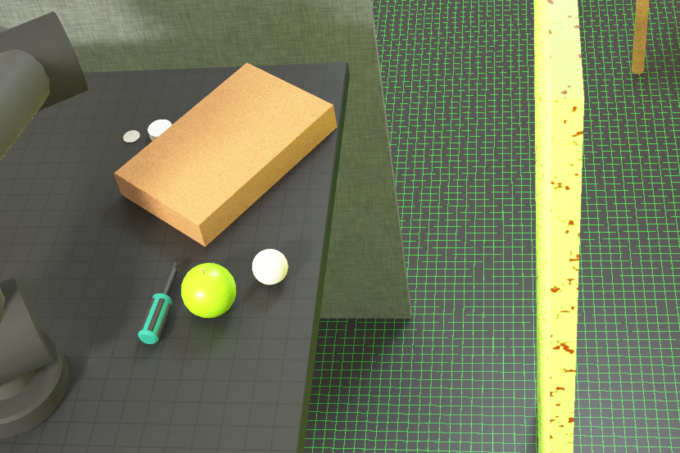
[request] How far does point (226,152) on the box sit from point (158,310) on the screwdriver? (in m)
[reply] 0.25 metres
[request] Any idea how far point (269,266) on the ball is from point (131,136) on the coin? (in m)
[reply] 0.36 metres
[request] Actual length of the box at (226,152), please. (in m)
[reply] 0.26 metres
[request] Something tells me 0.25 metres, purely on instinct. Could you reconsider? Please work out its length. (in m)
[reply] 0.26 metres
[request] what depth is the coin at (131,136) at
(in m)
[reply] 1.69 metres
